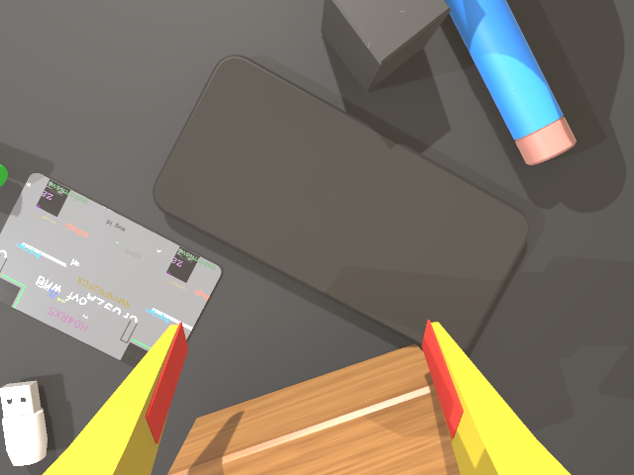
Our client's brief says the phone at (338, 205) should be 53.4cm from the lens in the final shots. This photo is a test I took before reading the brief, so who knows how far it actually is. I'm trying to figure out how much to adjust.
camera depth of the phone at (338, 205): 15.5cm
